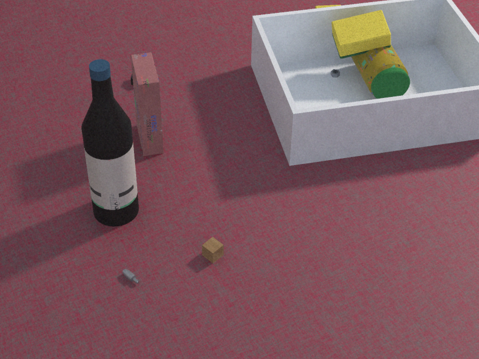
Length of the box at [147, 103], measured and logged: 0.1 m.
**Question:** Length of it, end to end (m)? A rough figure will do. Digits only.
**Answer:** 0.1

